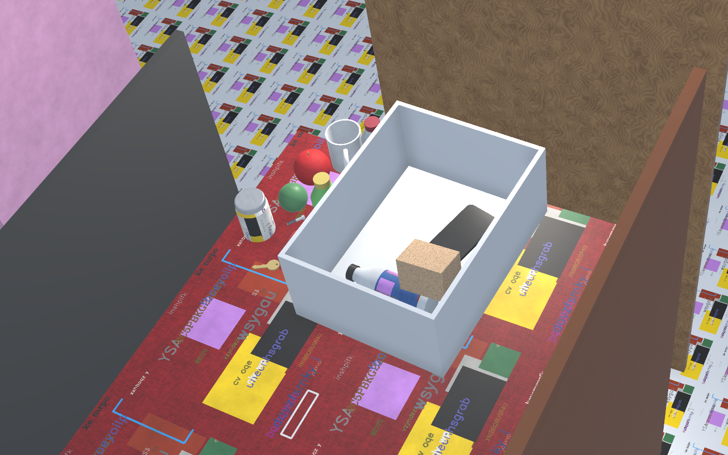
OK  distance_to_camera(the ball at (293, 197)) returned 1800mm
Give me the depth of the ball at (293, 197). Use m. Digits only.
1.8
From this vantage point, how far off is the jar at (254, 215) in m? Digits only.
1.75
